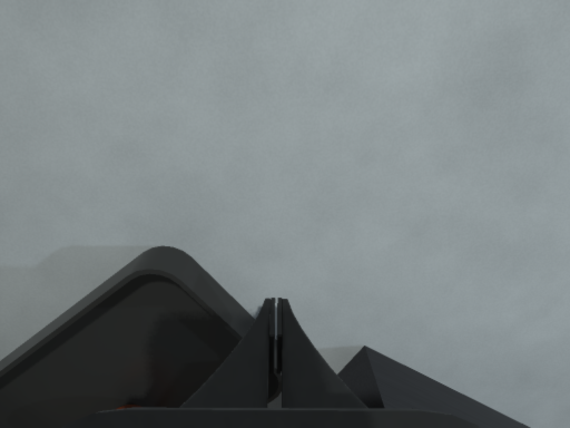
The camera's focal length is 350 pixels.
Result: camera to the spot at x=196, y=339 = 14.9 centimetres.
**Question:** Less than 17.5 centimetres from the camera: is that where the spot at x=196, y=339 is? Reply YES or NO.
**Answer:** YES

